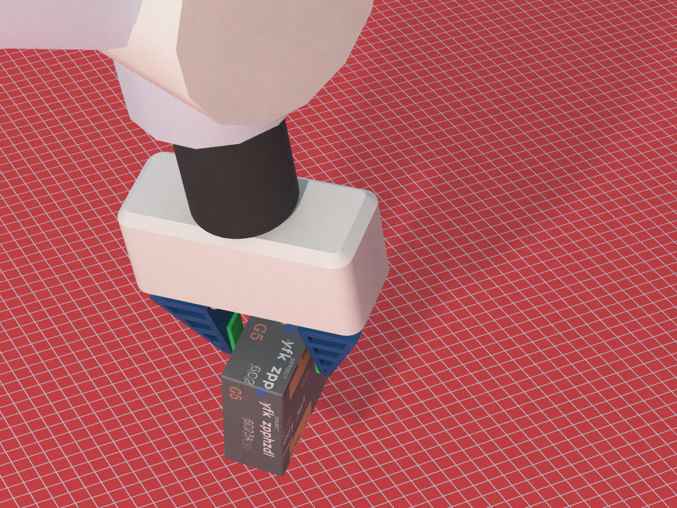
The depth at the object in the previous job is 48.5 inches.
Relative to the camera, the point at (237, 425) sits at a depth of 40.7 inches.
